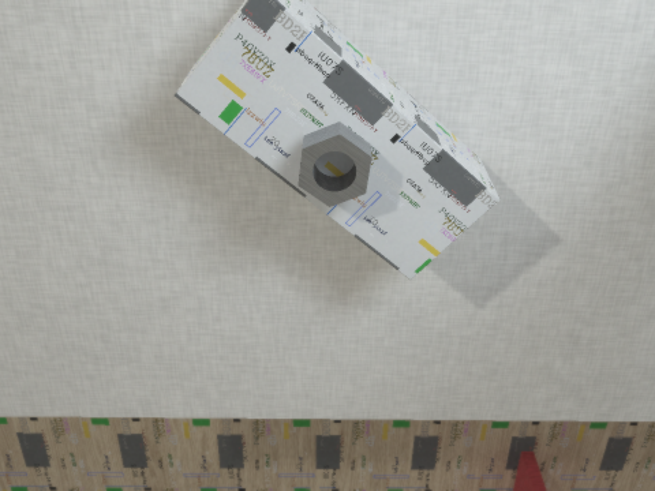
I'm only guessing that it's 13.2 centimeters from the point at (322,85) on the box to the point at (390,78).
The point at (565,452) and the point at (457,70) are 152.4 centimeters apart.
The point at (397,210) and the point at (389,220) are 0.8 centimeters apart.
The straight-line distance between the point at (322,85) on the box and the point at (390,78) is 7.5 centimeters.
